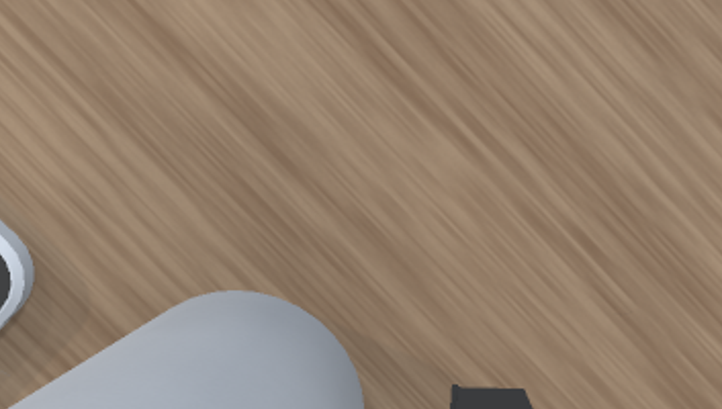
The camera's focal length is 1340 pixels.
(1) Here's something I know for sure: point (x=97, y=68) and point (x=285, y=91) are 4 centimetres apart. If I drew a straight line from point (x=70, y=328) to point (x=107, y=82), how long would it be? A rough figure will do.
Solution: 5 centimetres
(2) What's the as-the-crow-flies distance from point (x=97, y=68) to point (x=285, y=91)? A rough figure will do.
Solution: 4 centimetres
